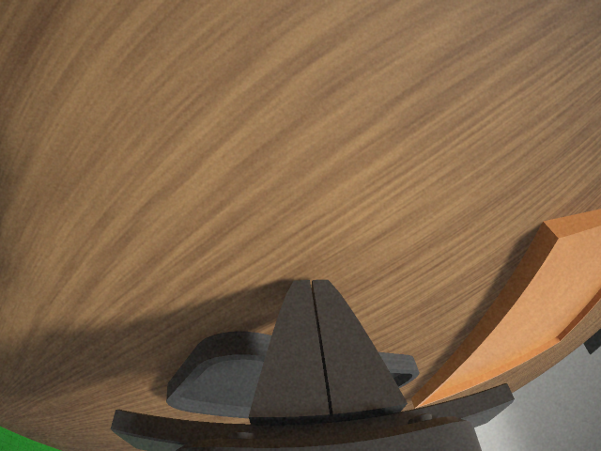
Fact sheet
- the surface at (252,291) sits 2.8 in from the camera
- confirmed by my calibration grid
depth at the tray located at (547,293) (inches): 4.4
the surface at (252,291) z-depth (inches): 2.8
